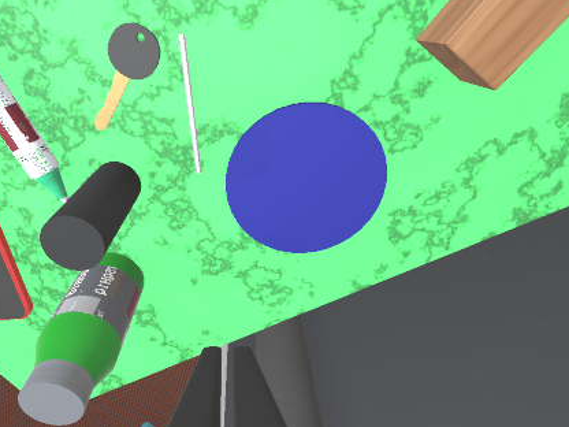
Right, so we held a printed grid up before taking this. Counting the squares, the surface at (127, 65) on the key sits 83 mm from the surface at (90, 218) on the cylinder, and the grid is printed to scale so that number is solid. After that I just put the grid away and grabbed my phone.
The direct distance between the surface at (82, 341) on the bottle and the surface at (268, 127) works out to 145 mm.
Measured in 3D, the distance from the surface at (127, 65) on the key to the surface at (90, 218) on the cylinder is 83 mm.
